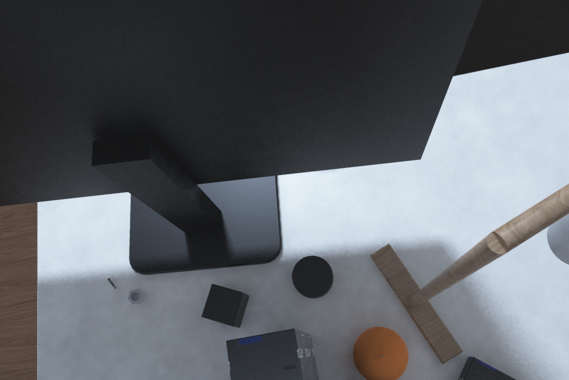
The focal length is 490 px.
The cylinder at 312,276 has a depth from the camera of 64.8 cm.
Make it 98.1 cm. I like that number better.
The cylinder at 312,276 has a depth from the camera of 64.8 cm.
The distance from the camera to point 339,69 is 37.2 cm.
